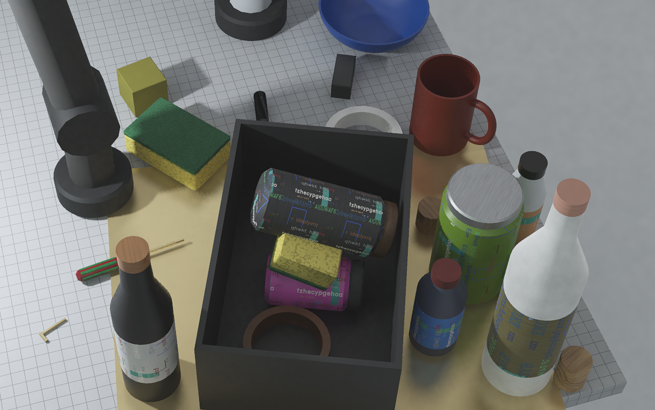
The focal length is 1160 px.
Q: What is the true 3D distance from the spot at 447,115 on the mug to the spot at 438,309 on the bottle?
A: A string stretched from the spot at 447,115 on the mug to the spot at 438,309 on the bottle would measure 28.5cm.
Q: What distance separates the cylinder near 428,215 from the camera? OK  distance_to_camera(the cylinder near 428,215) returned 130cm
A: The distance from the camera to the cylinder near 428,215 is 130cm.
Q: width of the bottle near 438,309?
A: The width across the bottle near 438,309 works out to 5.1cm.
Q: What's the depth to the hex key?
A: Measured from the camera, the hex key is 122.5cm away.
